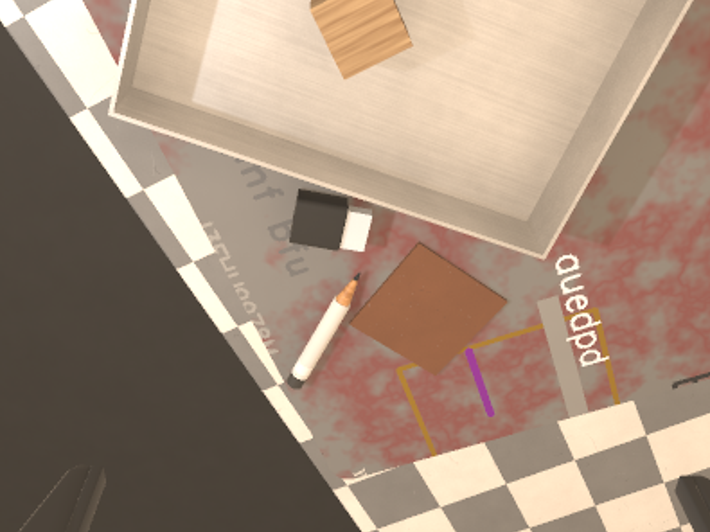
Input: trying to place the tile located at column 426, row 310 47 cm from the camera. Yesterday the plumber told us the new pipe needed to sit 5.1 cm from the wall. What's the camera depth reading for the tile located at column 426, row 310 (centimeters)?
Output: 48.3 cm.
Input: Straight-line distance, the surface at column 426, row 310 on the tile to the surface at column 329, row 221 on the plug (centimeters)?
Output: 9.2 cm.
